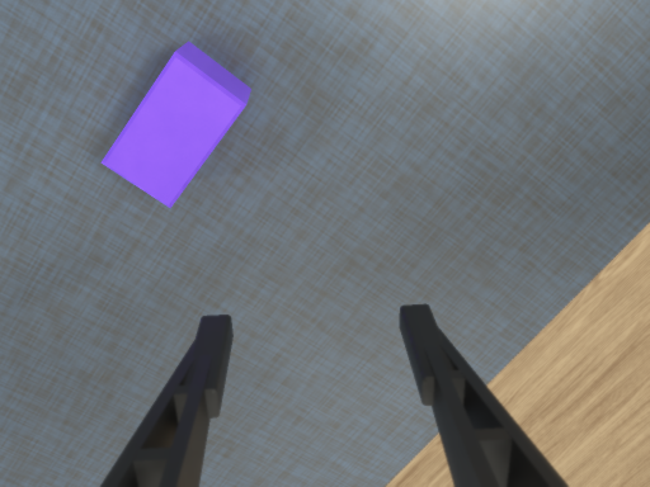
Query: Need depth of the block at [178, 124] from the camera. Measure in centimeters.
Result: 21.8 cm
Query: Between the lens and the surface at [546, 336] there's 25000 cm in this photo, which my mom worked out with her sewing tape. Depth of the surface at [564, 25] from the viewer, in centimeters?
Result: 24.3 cm
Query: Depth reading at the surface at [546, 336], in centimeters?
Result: Roughly 117.2 cm. The 25000 cm figure must have the wrong number or unit.
